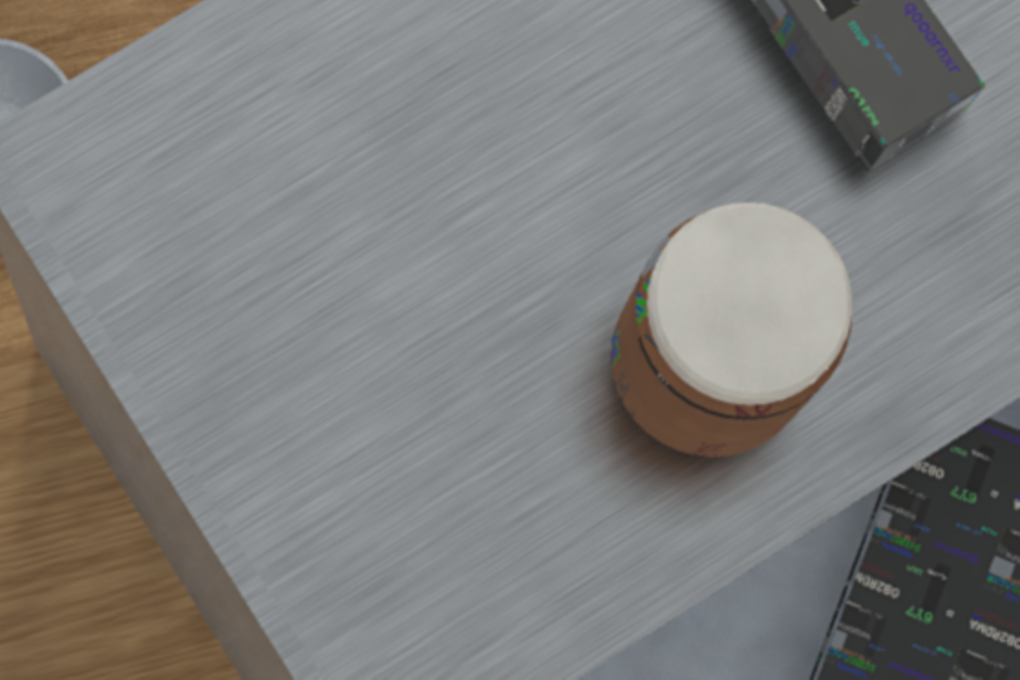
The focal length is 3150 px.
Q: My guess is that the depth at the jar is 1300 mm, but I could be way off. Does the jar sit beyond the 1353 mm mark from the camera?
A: Nope
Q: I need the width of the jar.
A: 79 mm
